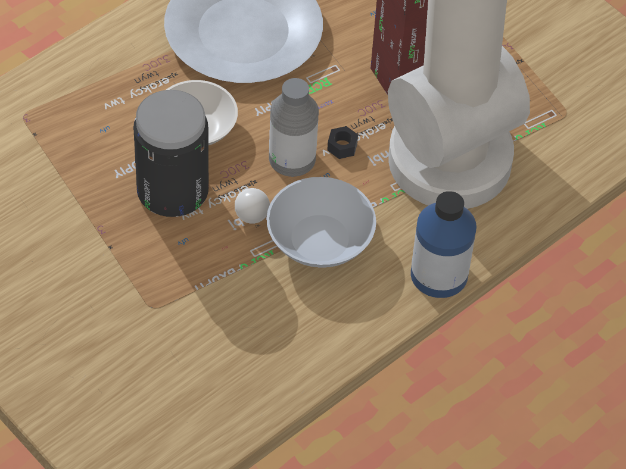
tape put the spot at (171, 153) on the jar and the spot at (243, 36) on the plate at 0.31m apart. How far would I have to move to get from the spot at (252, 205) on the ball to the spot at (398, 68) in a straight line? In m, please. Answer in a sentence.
It comes to 0.25m.
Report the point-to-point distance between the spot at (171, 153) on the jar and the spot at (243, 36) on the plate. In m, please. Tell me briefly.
Straight line: 0.31m.
